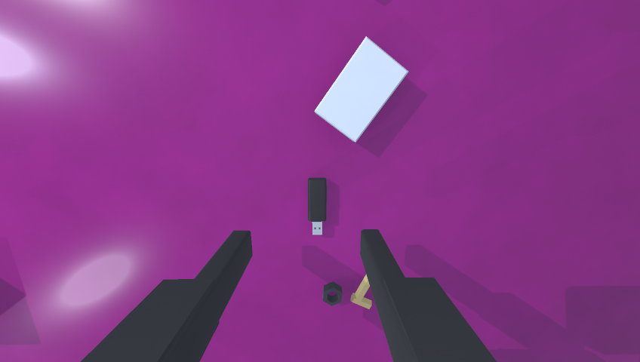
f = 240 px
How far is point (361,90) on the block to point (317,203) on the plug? approximately 8.7 centimetres
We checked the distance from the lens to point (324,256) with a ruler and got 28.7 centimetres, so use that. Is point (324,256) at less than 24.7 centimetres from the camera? no
